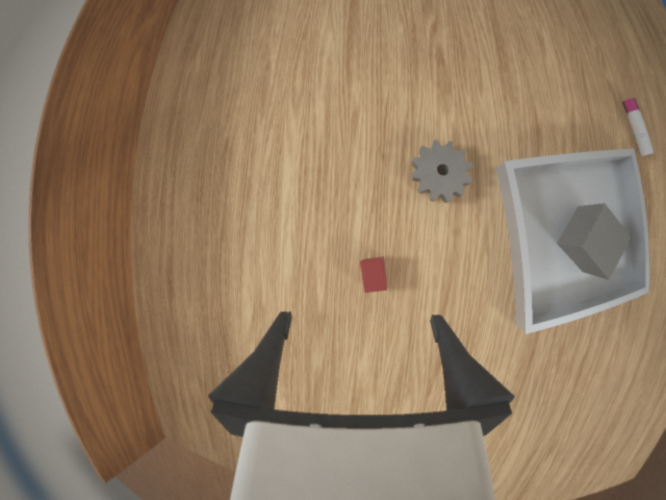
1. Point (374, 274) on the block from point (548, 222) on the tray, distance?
Estimated: 187 millimeters.
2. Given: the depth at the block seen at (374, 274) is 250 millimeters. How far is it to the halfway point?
Going by the figure you gave, it's 125 millimeters.
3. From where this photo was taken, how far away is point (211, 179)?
The depth is 316 millimeters.
